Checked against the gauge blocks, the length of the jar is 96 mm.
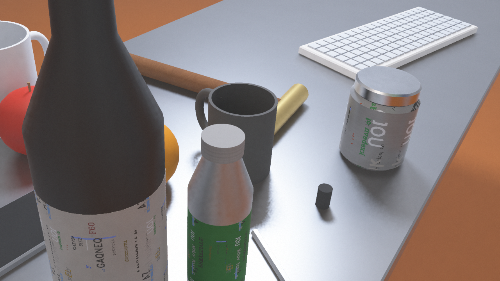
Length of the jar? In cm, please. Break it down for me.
Actual size ≈ 9.6 cm (given)
There's nothing to calculate: the length is 9.6 cm.
